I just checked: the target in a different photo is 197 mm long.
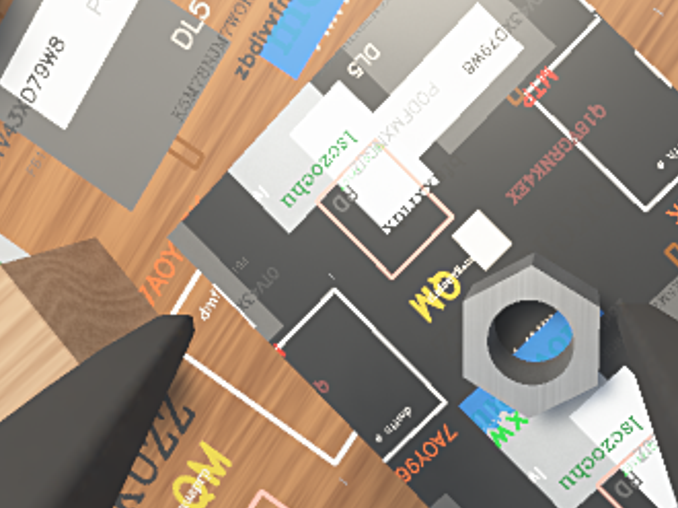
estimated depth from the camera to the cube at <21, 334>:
252 mm
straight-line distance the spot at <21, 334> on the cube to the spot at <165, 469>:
81 mm
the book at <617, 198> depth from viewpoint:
225 mm
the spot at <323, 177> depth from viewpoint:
251 mm
